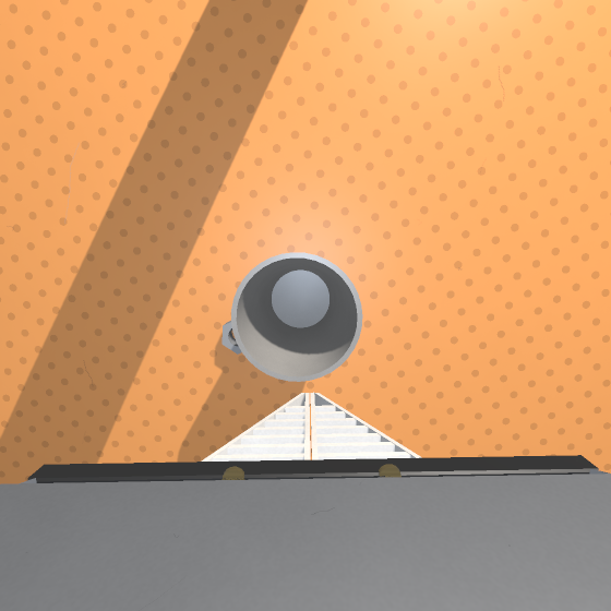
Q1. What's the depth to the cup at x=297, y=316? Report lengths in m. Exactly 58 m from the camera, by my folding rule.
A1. It looks closer to 0.287 m, so I'd double-check that 58 m.

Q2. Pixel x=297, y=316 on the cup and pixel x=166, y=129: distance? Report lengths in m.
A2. About 0.174 m.

